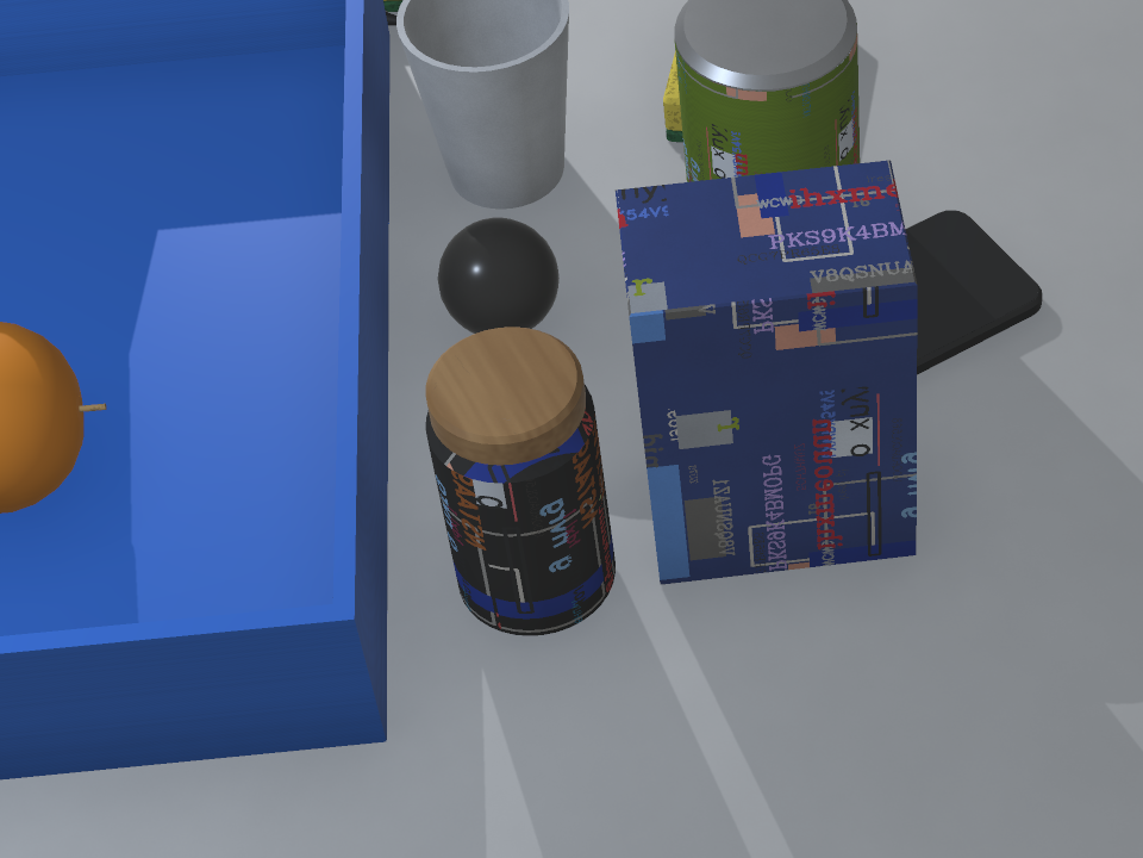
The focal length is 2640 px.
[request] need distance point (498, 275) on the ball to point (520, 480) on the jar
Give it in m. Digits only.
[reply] 0.163
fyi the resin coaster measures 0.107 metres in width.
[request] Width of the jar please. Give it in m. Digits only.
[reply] 0.059
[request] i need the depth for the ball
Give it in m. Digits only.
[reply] 1.068
